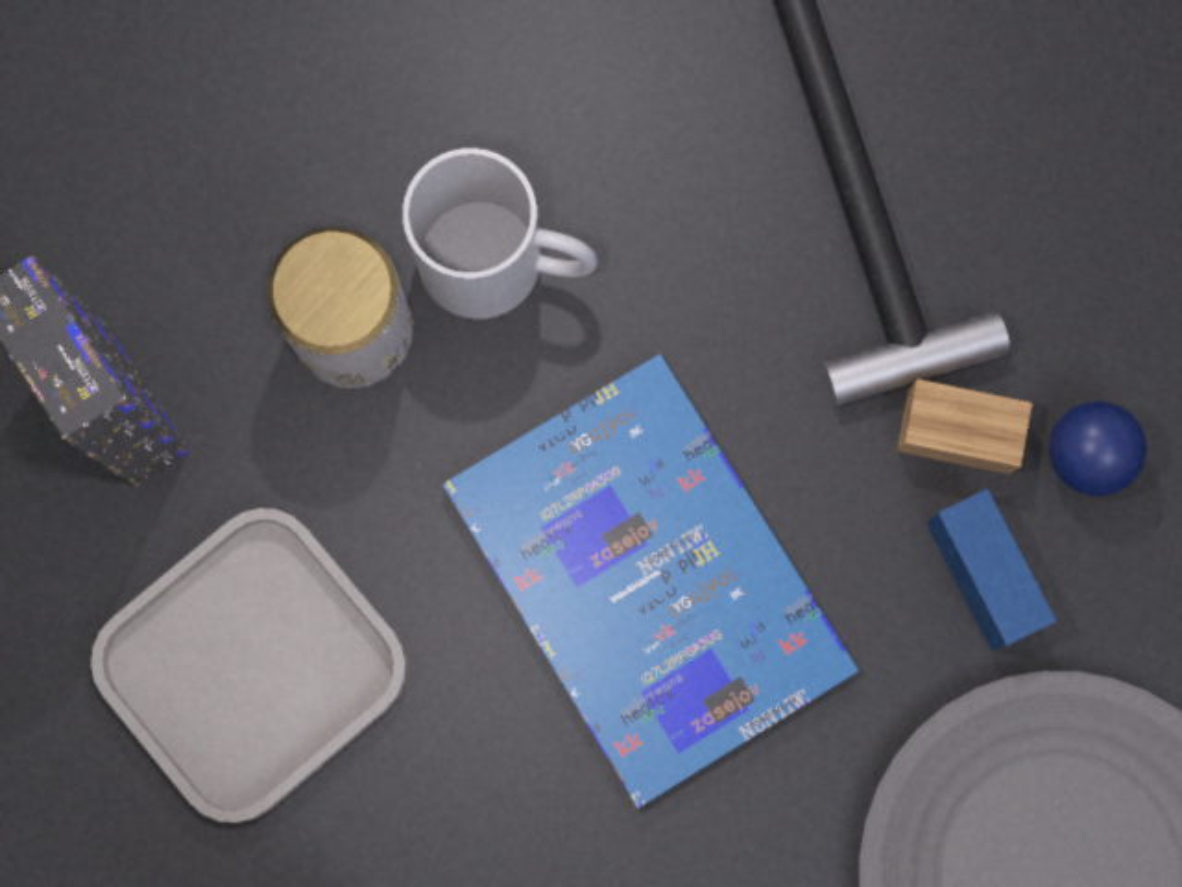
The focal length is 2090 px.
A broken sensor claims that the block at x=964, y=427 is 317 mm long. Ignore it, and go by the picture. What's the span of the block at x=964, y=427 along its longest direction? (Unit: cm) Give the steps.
Depth ≈ 124.0 cm
Edges: (903, 414), (1024, 439)
Size in pixels = √((1024 - 903)² + (439 - 414)²) = 124 px
Physical size = depth · size in pixels / focal length = 124.0 · 124 / 2090 = 7.4 cm
